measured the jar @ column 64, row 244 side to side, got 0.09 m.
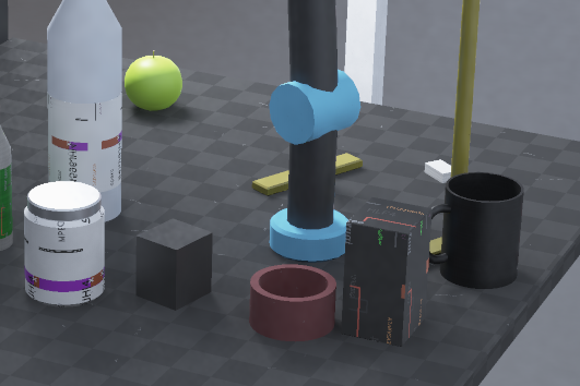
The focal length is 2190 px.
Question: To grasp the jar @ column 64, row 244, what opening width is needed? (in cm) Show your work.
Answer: Physical size = 9.0 cm (from the question)
There's nothing to calculate: the width is 9.0 cm.
